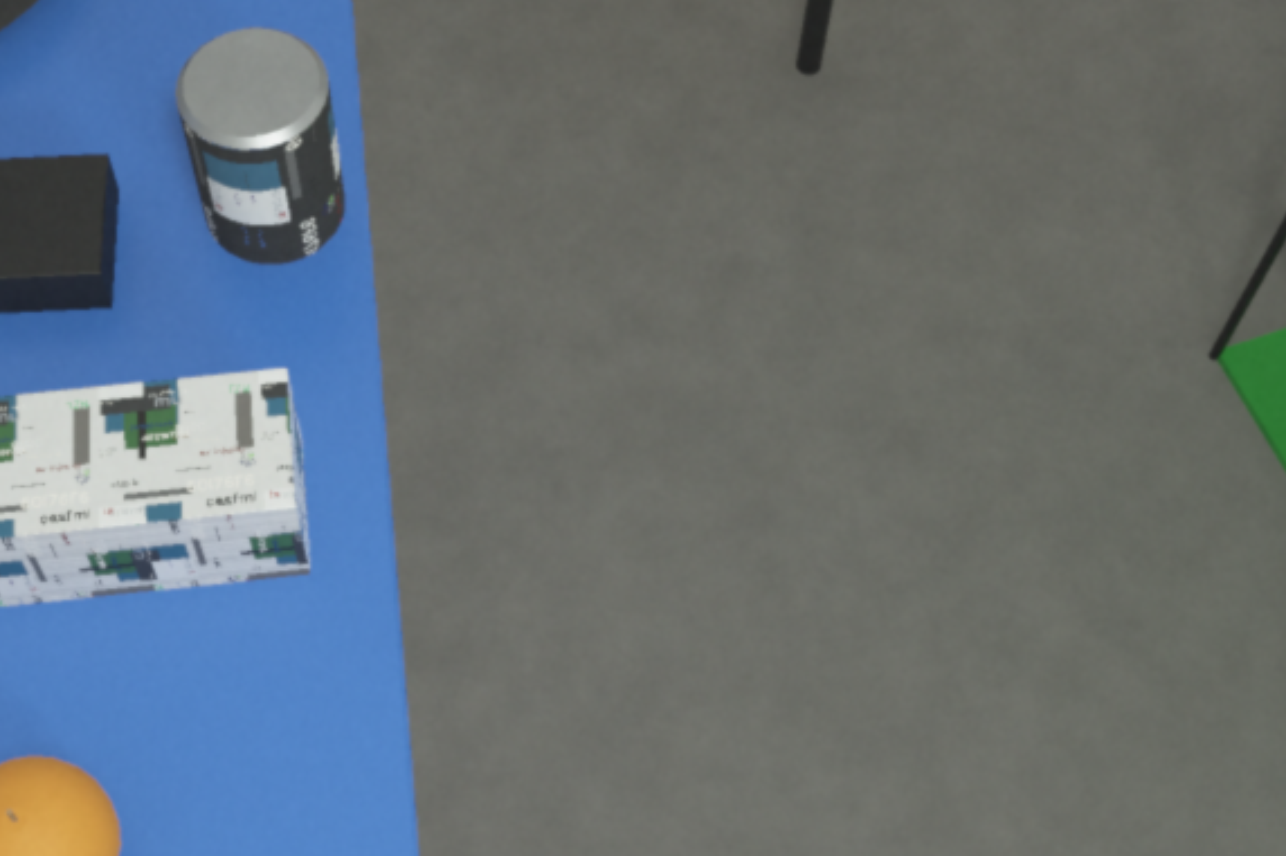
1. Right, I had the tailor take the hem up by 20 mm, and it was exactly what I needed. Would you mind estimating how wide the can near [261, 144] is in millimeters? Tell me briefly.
For the can near [261, 144], the width is 71 mm.
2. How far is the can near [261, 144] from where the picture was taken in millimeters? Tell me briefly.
The distance from the camera to the can near [261, 144] is 979 mm.
